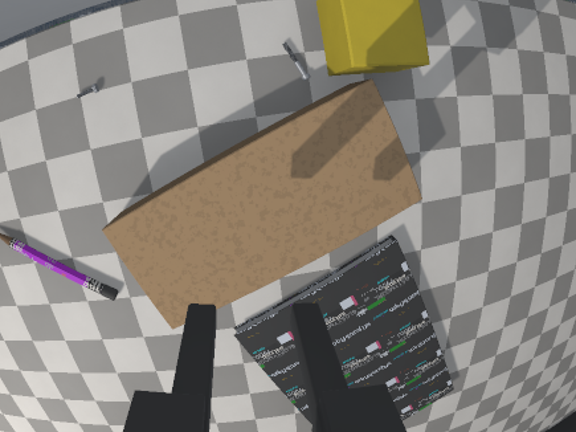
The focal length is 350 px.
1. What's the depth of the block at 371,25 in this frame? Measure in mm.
The block at 371,25 sits 183 millimeters from the camera.
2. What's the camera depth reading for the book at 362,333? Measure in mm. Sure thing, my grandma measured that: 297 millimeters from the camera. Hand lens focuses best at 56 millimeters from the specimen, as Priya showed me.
The camera is separated from the book at 362,333 by 297 millimeters.
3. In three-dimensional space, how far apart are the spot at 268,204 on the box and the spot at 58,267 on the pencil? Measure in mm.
The segment joining the spot at 268,204 on the box and the spot at 58,267 on the pencil has a length of 186 millimeters.
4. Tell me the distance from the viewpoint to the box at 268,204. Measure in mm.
The box at 268,204 sits 214 millimeters from the camera.
